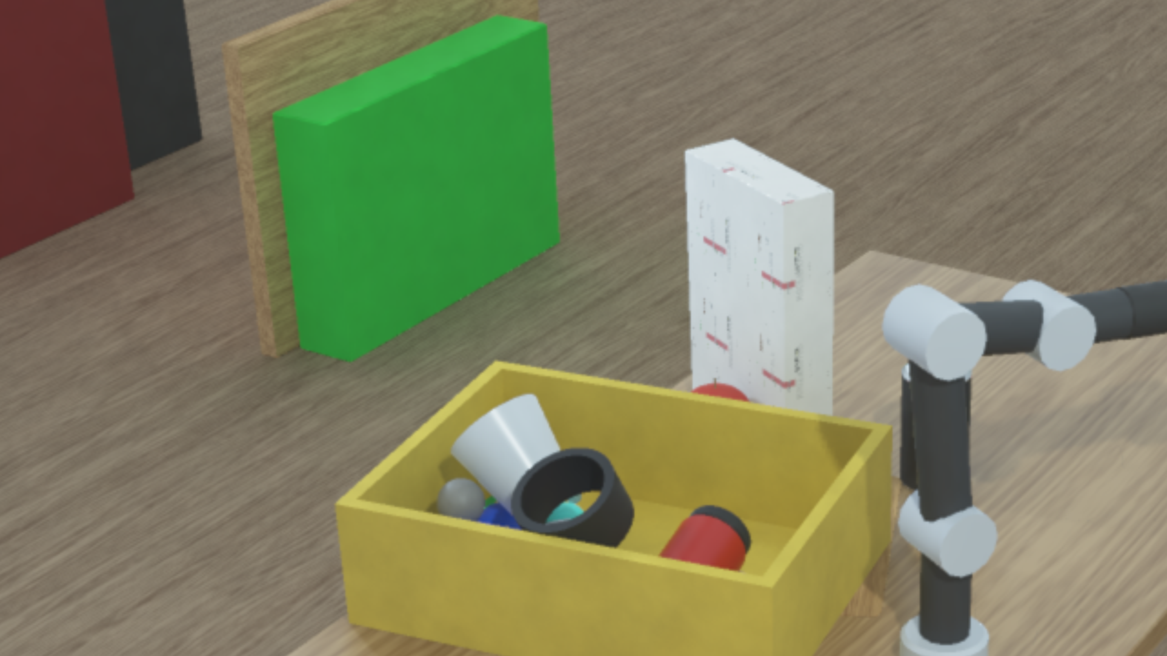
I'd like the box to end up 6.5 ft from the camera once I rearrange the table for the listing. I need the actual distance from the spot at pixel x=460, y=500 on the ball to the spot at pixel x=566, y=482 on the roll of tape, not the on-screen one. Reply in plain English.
The vector from the spot at pixel x=460, y=500 on the ball to the spot at pixel x=566, y=482 on the roll of tape has a length of 0.3 ft.

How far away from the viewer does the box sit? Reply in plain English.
In camera coordinates, the box has a depth of 7.2 ft.

